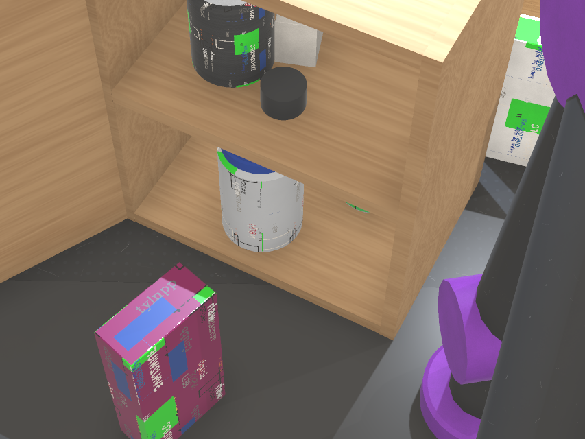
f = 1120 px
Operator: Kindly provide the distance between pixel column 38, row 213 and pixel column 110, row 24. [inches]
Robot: 8.7 inches
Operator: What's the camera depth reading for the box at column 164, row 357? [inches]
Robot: 35 inches
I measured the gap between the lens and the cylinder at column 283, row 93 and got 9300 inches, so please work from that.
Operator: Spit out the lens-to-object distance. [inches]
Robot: Roughly 37.6 inches. The 9300 inches figure must have the wrong number or unit.
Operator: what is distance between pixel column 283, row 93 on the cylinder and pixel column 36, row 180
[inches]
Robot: 9.8 inches
